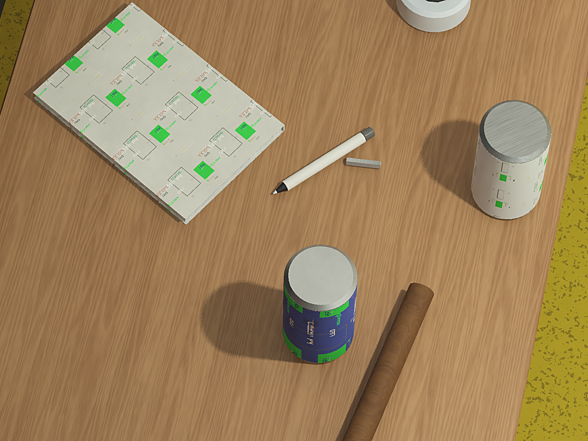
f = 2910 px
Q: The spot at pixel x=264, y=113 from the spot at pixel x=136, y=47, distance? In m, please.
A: 0.14 metres
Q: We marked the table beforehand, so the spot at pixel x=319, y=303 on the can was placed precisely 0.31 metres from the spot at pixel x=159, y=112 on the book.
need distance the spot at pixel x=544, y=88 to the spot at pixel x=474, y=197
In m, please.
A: 0.14 metres
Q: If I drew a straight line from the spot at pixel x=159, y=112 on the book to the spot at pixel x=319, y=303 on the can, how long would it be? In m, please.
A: 0.31 metres
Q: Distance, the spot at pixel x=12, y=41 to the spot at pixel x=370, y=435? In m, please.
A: 1.09 metres
